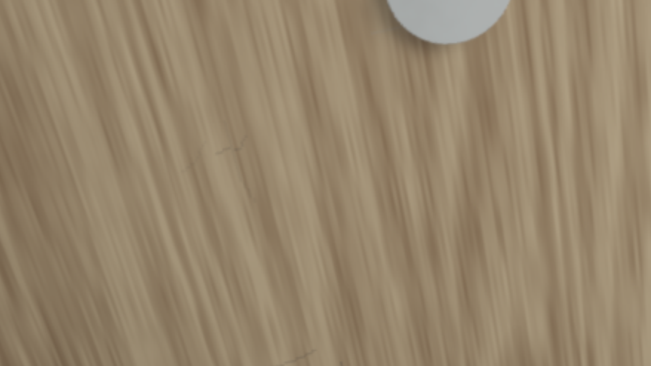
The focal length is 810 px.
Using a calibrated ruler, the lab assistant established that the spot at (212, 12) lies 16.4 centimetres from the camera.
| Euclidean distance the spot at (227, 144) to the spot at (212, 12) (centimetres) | 2.7 |
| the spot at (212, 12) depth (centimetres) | 16.4 |
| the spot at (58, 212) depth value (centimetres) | 17.8 |
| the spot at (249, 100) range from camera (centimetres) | 17 |
